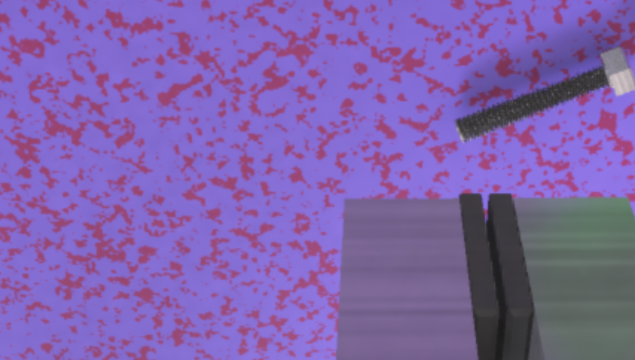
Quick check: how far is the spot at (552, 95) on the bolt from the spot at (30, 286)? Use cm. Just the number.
9
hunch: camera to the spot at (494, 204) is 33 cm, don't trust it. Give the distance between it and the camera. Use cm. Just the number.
9
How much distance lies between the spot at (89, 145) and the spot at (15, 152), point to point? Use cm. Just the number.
1
